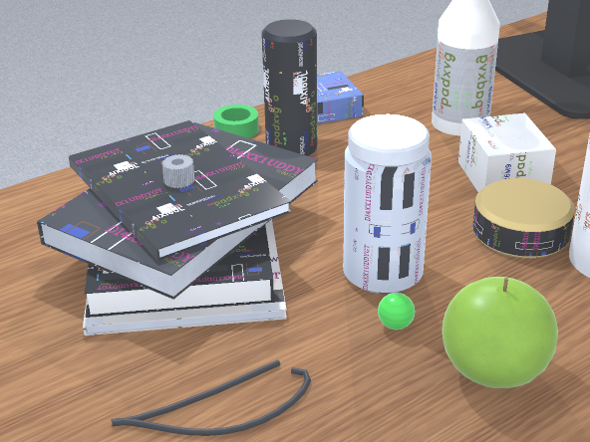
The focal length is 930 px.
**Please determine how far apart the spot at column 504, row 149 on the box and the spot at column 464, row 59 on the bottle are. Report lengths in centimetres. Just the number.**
13

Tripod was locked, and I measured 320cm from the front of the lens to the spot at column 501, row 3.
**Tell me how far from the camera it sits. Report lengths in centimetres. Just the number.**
320

